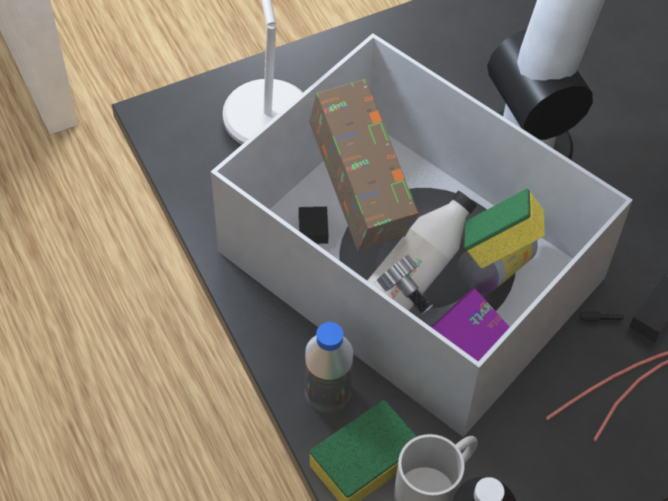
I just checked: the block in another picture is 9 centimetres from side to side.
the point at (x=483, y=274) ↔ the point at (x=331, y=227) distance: 23 centimetres
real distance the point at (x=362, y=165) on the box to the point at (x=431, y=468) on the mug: 36 centimetres
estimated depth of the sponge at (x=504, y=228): 149 centimetres
